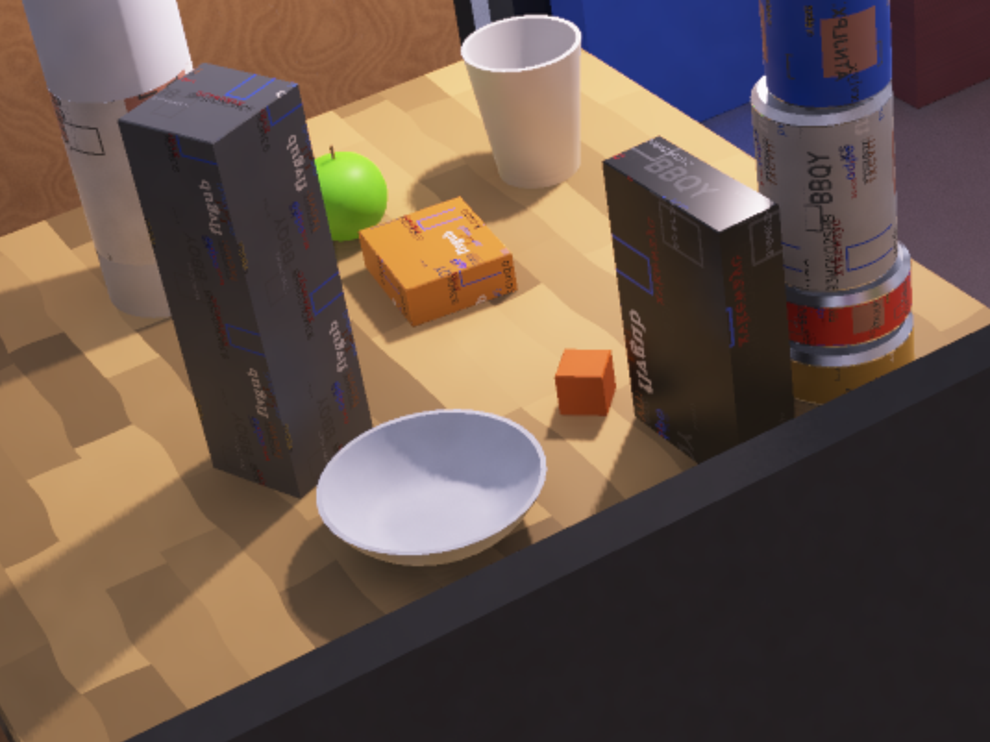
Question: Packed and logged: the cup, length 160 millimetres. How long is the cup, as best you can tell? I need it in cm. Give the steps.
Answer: Actual size ≈ 16.0 cm, as given
There's nothing to calculate: the length is 16.0 cm.
